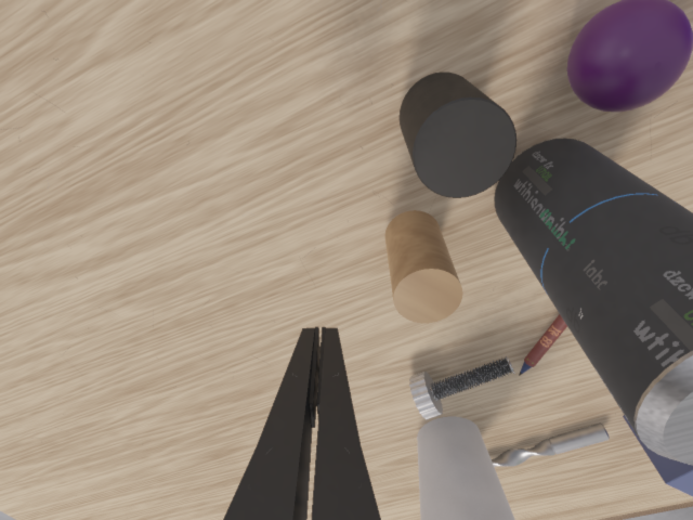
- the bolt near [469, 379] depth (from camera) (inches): 10.4
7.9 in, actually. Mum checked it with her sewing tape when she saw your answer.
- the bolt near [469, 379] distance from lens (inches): 7.9
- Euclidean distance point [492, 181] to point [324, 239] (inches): 3
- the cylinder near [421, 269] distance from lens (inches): 5.2
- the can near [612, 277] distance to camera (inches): 3.6
